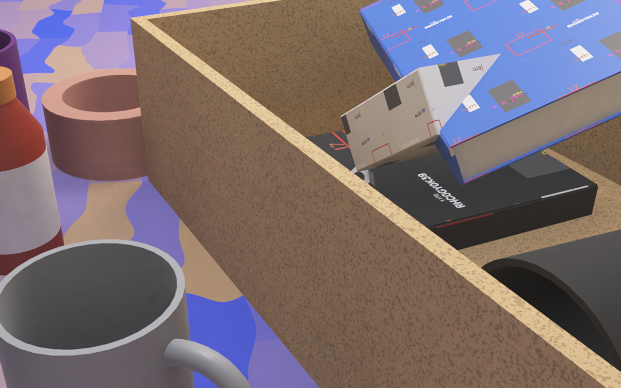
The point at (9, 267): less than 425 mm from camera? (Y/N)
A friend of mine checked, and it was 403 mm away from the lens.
Y
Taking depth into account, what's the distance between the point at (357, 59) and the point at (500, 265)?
315 mm
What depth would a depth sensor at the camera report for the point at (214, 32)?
472 mm
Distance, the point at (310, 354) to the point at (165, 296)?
78 mm
